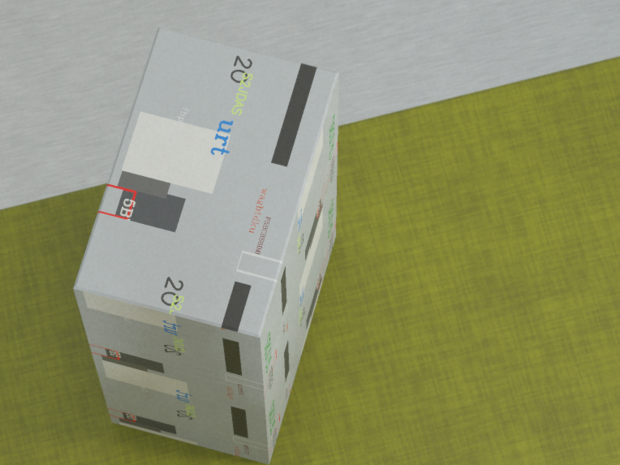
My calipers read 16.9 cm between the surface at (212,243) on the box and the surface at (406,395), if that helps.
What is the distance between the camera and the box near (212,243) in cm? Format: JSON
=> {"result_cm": 78.6}
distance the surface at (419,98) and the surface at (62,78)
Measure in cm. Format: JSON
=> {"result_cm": 28.3}
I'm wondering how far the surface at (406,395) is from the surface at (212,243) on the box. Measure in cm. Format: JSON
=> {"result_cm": 16.9}
